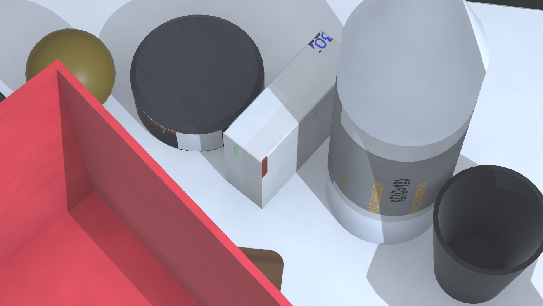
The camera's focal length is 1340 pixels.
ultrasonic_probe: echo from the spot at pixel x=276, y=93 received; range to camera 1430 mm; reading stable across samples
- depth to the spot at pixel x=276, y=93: 1430 mm
